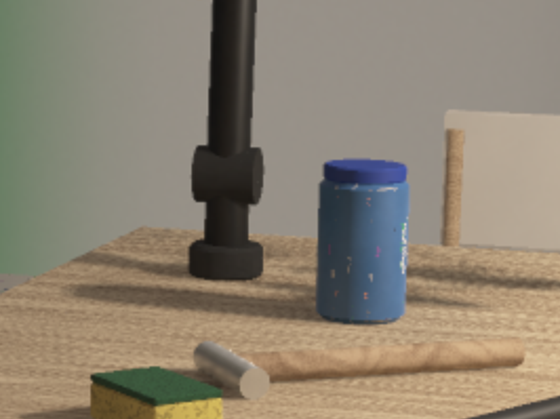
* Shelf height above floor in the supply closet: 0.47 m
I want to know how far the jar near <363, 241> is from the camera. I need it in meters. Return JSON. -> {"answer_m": 2.02}
